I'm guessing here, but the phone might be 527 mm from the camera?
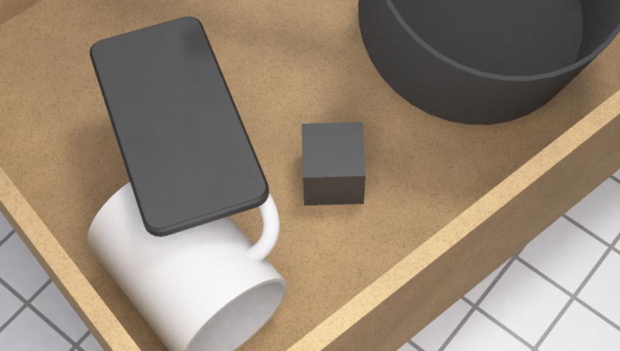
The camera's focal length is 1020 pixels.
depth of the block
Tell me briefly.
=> The range from the camera to the block is 674 mm.
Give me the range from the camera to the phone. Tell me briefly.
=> The phone has a depth from the camera of 624 mm.
